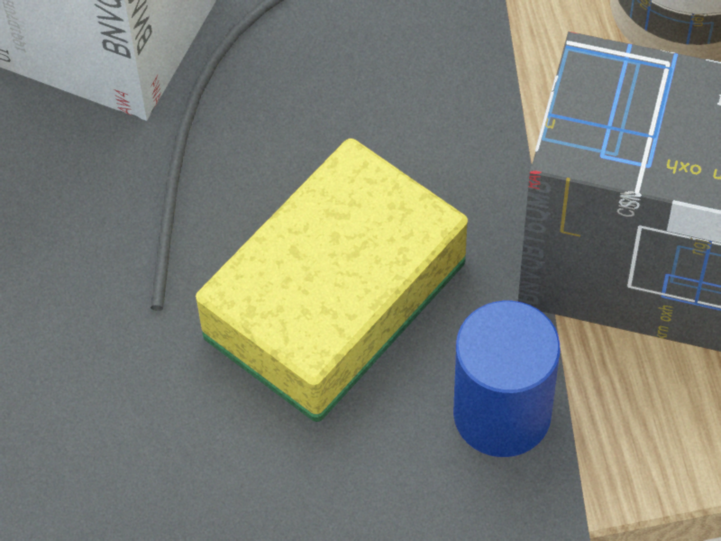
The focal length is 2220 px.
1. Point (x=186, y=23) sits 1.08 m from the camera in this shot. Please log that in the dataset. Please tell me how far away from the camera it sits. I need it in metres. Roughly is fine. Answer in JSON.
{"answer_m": 1.08}
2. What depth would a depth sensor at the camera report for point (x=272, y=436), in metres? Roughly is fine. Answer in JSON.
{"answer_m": 0.99}
